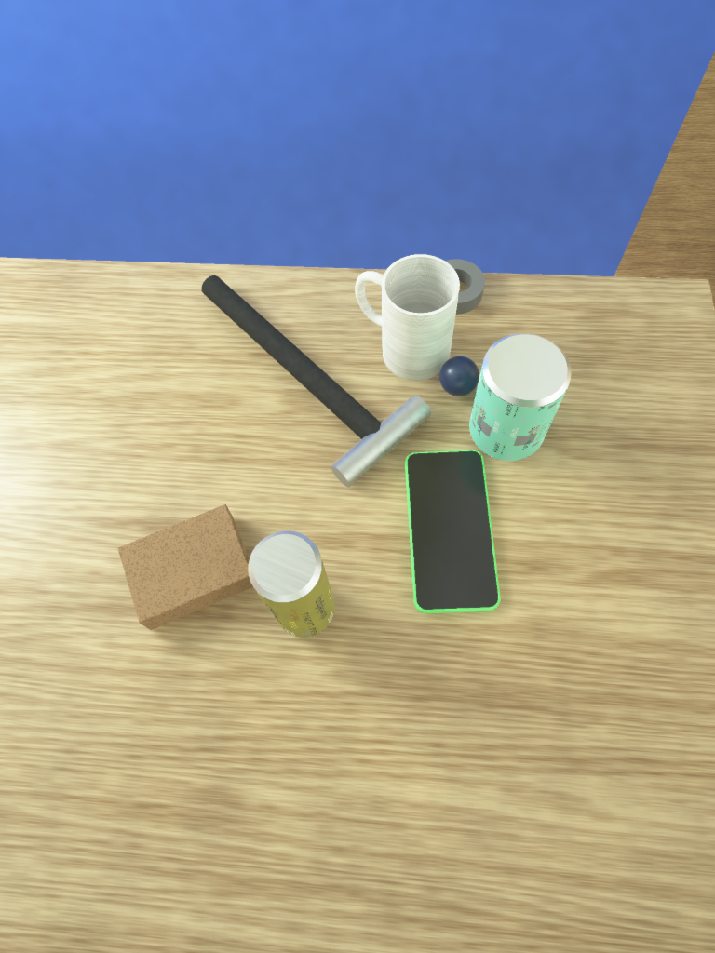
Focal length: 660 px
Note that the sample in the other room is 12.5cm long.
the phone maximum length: 15.5cm
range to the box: 57.9cm
